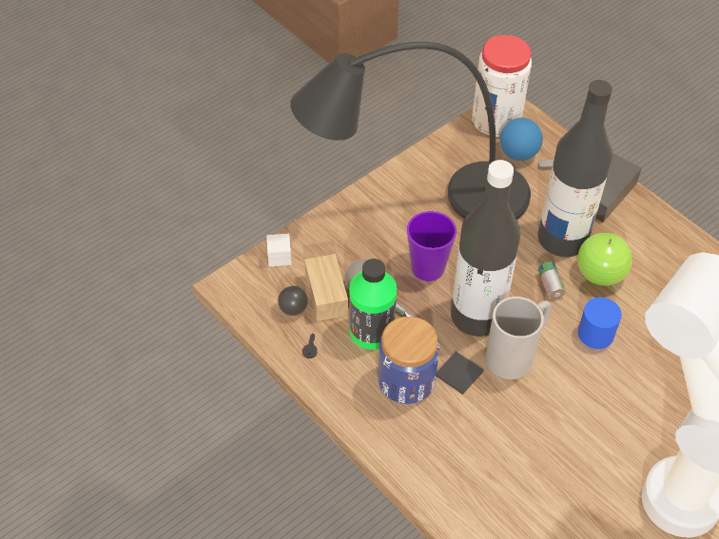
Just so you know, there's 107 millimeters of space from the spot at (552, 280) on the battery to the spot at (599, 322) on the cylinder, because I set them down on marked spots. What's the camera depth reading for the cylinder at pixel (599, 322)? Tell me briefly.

1470 millimeters.

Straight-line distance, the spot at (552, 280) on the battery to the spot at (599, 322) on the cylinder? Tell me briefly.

It's 107 millimeters, as stated.

